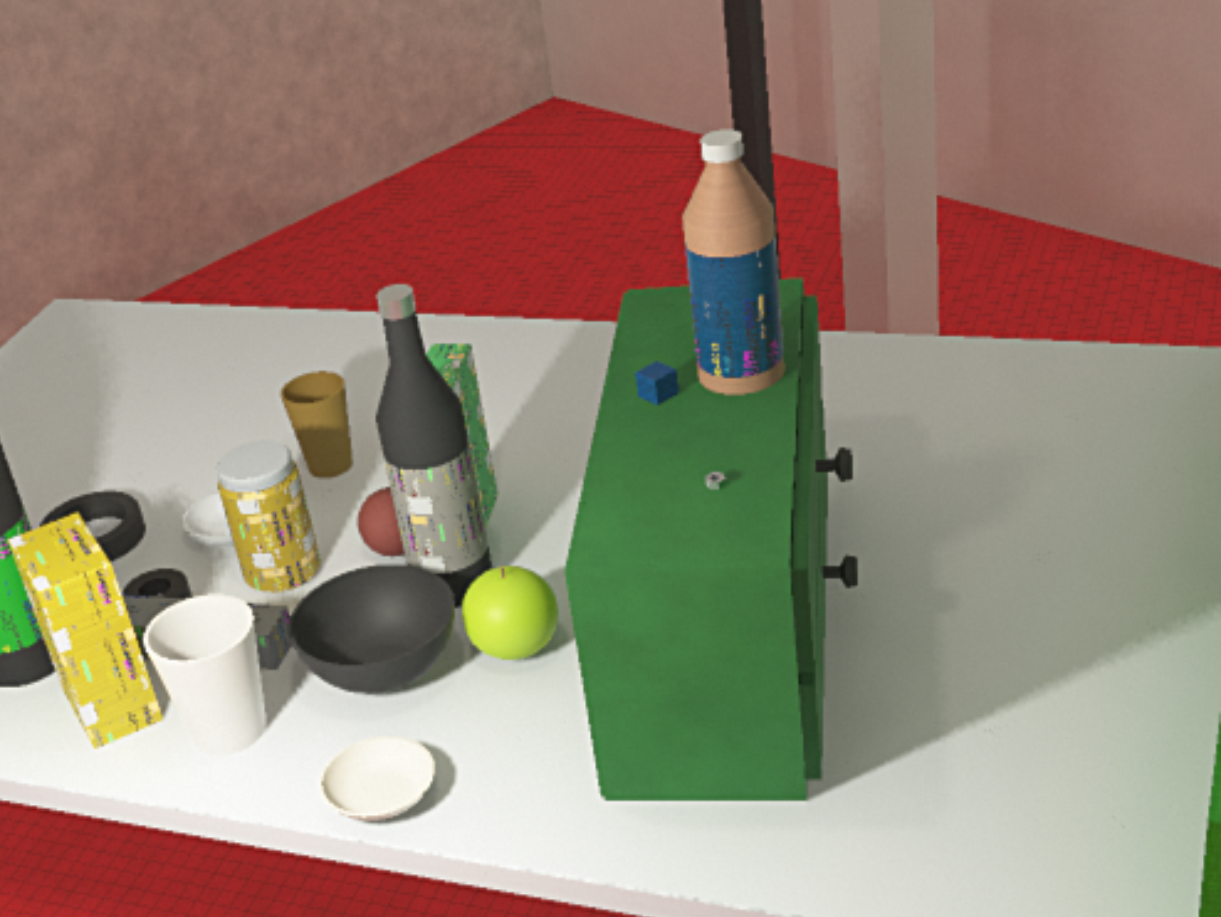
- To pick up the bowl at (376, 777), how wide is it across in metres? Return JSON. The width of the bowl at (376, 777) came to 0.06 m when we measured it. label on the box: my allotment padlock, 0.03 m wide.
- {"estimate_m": 0.06}
